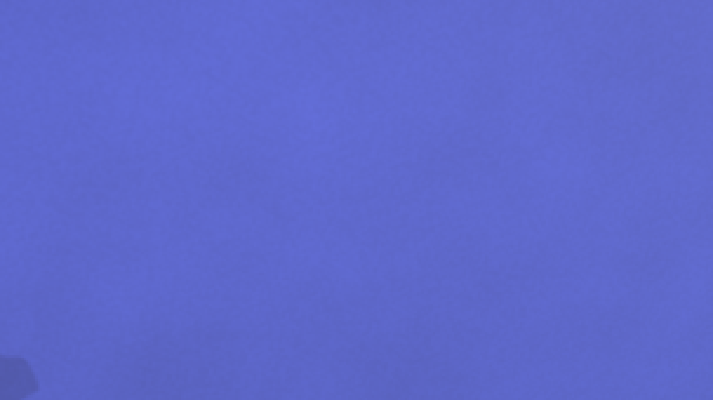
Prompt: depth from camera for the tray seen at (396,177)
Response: 15.3 cm

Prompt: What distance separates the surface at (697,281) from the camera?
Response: 16.9 cm

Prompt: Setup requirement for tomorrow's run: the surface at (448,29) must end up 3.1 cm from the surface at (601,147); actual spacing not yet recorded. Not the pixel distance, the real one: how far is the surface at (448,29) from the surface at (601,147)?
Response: 2.9 cm

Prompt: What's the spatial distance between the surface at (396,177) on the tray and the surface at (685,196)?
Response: 4.3 cm

